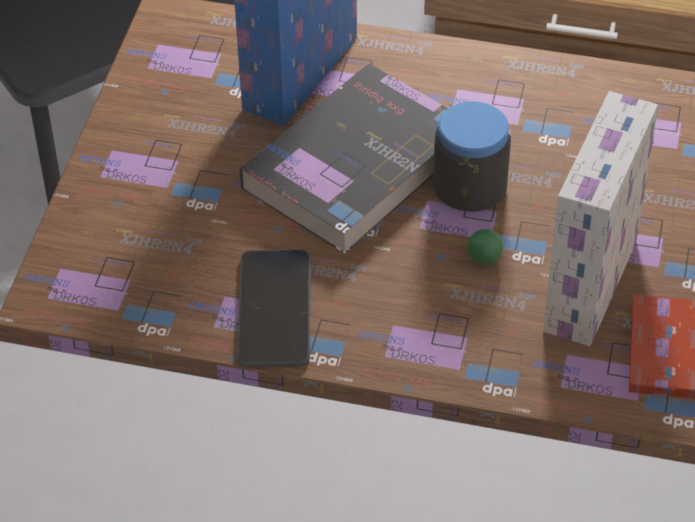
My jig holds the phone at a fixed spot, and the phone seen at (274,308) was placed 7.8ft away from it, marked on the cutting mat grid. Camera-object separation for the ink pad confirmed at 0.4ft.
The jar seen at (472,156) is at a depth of 7.9ft.
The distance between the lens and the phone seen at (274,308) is 7.8ft.
